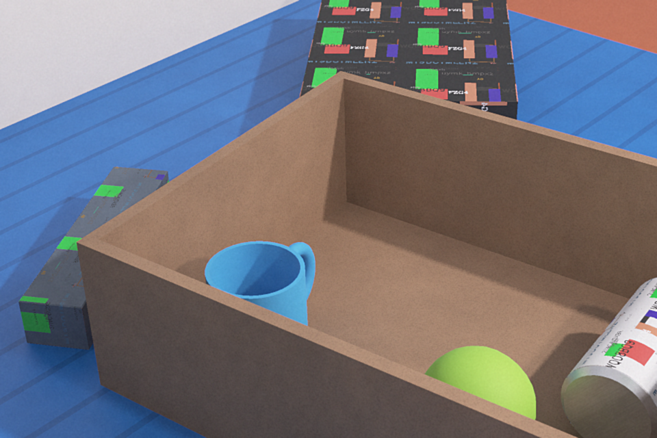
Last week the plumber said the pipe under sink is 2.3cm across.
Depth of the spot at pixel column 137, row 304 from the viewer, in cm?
The spot at pixel column 137, row 304 has a depth from the camera of 76.1cm.
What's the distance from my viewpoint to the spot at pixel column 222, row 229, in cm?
The spot at pixel column 222, row 229 has a depth from the camera of 88.3cm.
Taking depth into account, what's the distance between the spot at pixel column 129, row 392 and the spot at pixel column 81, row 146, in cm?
Straight-line distance, the spot at pixel column 129, row 392 to the spot at pixel column 81, row 146: 37.7cm.
